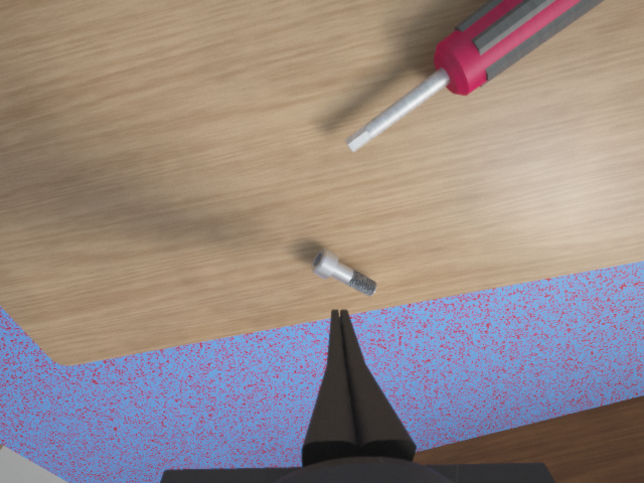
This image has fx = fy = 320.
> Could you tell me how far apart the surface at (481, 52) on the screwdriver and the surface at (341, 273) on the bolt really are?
I'd say 115 millimetres.
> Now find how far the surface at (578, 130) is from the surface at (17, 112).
Roughly 259 millimetres in a straight line.
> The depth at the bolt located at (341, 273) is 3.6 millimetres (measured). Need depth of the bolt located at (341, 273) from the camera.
I think there's been a mix-up: it looks like 177 millimetres, not 3.6 millimetres.
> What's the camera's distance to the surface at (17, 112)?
The camera is 143 millimetres from the surface at (17, 112).
